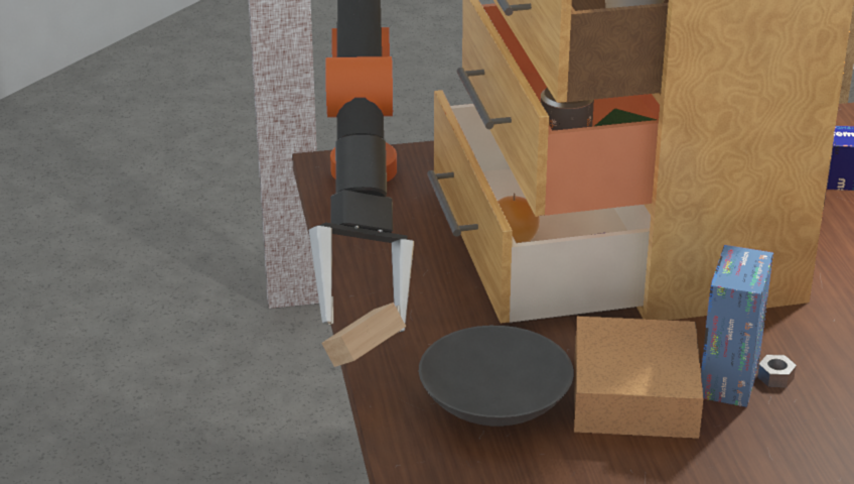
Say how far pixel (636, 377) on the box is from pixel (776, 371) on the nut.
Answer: Approximately 0.19 m.
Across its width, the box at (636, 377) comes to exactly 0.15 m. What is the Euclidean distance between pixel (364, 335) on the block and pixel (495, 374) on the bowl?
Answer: Approximately 0.19 m.
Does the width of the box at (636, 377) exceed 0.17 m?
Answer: No.
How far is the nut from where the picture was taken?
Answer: Approximately 2.03 m.
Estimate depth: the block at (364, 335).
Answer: Approximately 1.96 m.
